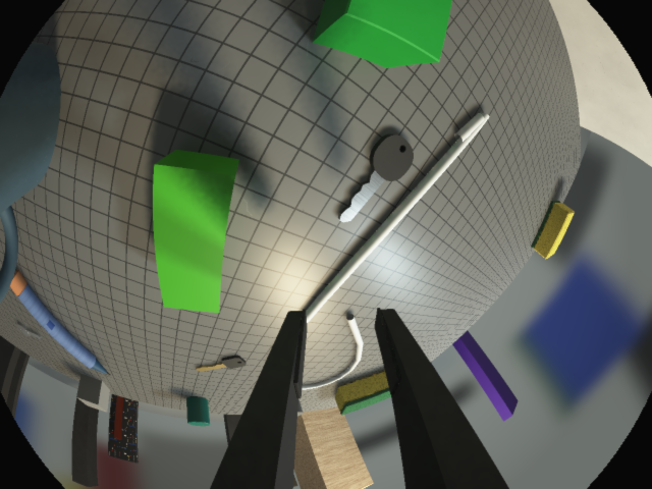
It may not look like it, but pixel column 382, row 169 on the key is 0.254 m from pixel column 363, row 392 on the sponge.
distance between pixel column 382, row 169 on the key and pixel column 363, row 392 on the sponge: 0.254 m
